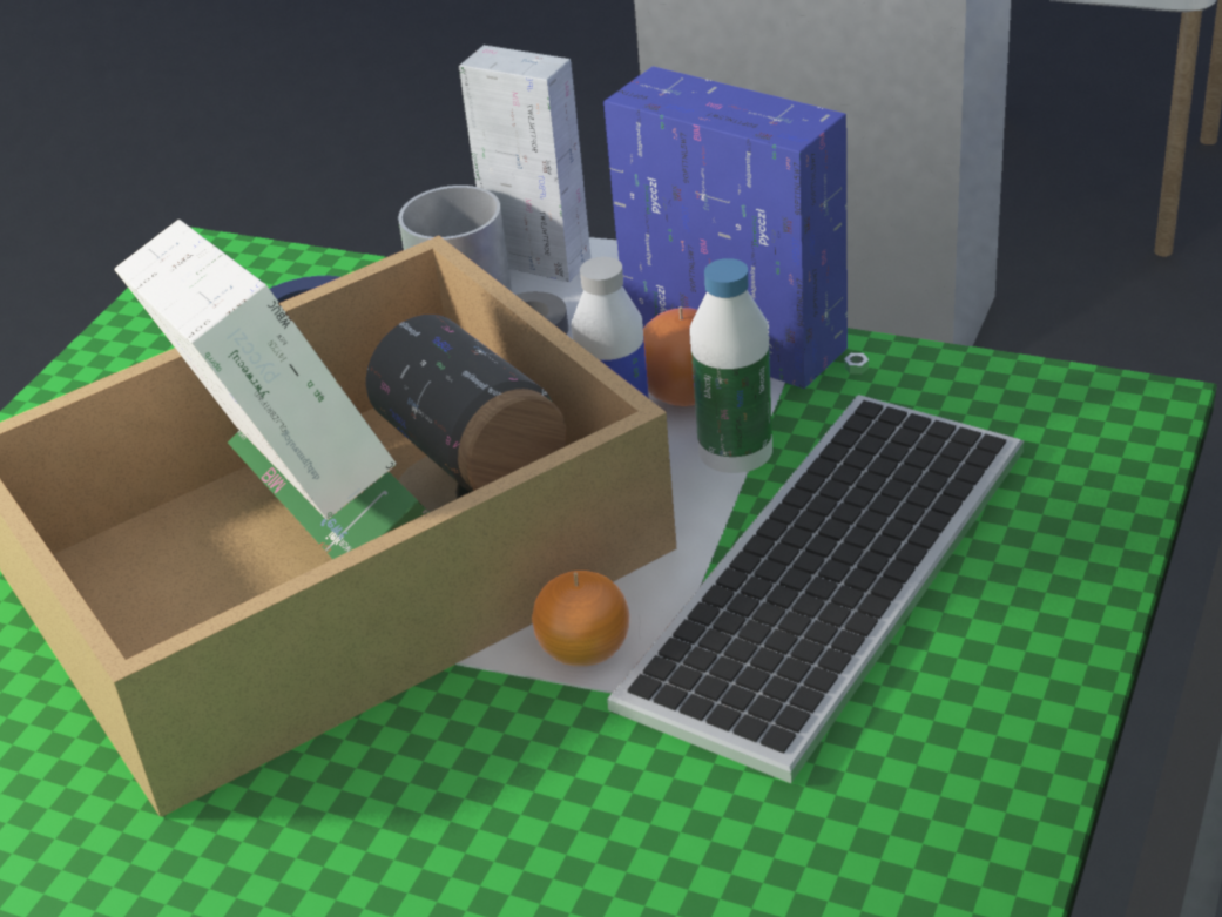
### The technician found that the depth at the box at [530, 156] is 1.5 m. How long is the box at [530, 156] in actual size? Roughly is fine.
~0.2 m

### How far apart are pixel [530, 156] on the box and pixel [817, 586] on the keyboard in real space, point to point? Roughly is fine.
~0.5 m

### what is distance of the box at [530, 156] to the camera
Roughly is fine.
1.5 m

